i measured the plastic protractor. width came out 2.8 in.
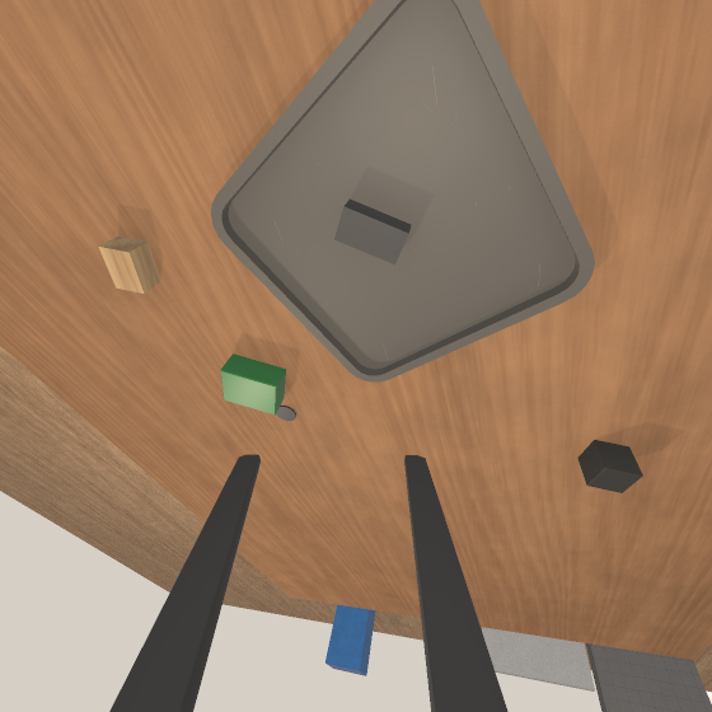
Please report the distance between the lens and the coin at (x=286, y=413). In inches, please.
14.3
